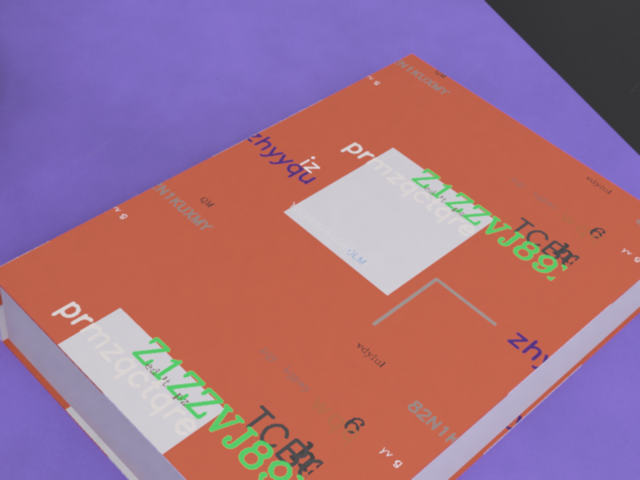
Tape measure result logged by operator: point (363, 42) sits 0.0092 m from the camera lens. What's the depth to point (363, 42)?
Roughly 0.48 m. The 0.0092 m figure must have the wrong number or unit.
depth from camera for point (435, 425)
Around 0.286 m.
